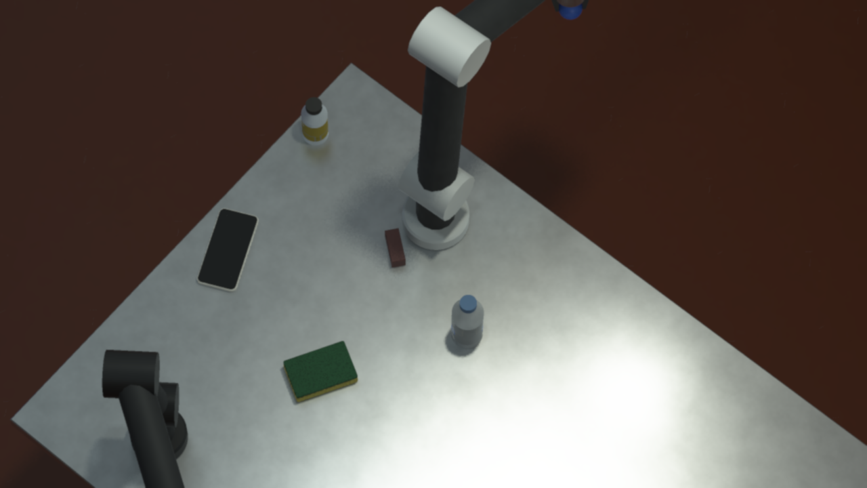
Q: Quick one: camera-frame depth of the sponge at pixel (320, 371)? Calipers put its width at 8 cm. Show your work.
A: Physical size = 8.0 cm (from the question)
Edges: (313, 350), (327, 391)
Apparent size = sqrt((327 - 313)^2 + (391 - 350)^2) = 43 px
Focal length ≈ 3050 px
Distance from the camera = focal length * physical size / apparent size = 3050 * 8.0 / 43 = 567.4 cm
